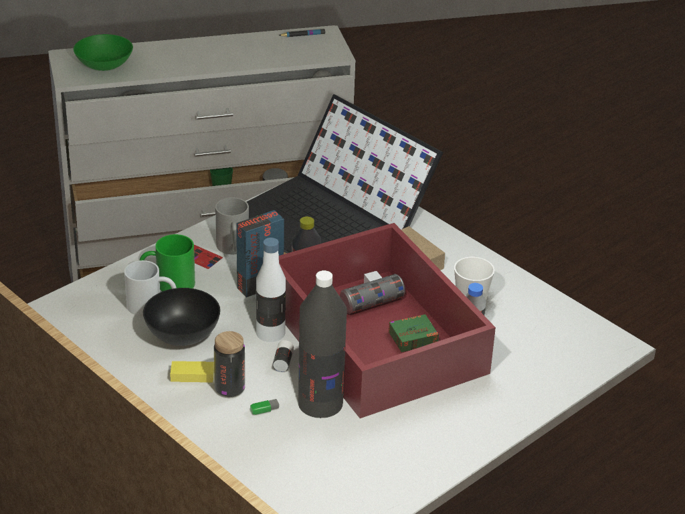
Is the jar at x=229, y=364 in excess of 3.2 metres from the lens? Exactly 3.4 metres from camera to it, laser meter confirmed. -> yep
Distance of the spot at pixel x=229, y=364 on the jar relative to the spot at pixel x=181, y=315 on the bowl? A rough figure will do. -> 0.3 metres
